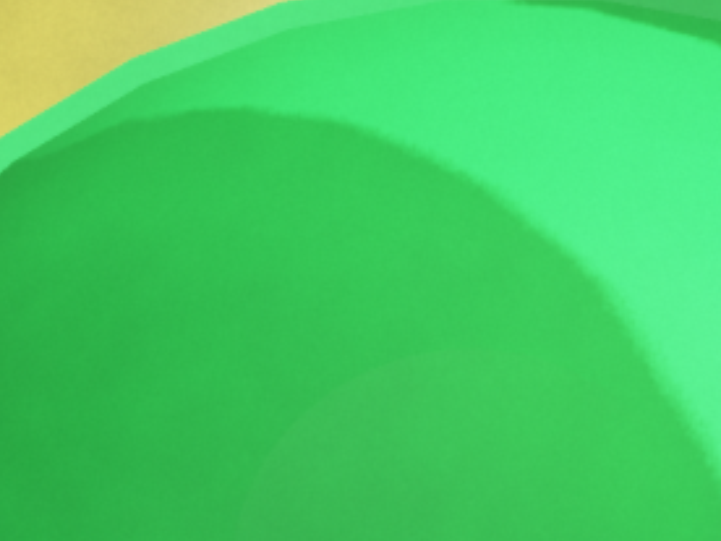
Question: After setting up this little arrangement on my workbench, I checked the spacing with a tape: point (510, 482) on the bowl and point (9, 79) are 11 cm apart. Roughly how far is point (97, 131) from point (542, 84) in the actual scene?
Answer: 6.3 cm

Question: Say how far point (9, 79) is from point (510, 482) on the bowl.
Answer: 11 cm

